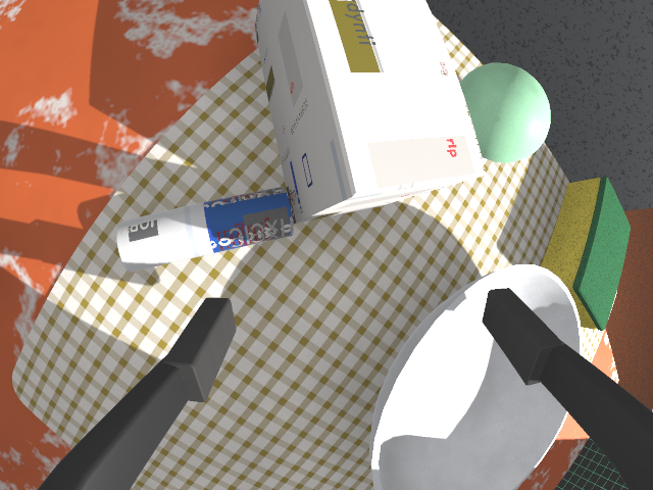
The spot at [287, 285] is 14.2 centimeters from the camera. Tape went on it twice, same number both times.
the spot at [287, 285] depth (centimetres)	14.2
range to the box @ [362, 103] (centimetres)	7.2
